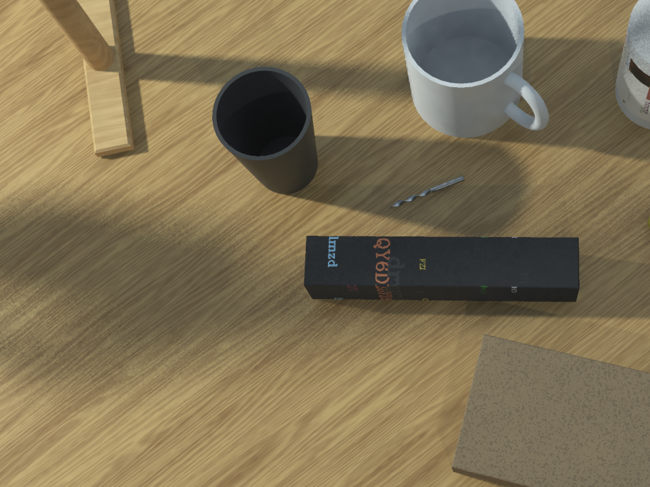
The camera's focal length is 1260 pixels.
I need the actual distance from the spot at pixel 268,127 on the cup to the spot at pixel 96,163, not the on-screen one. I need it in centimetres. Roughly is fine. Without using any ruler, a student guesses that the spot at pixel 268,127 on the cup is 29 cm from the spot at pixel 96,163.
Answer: 15
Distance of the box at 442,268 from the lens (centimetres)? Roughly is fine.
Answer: 90
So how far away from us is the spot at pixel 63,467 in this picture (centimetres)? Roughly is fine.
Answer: 94
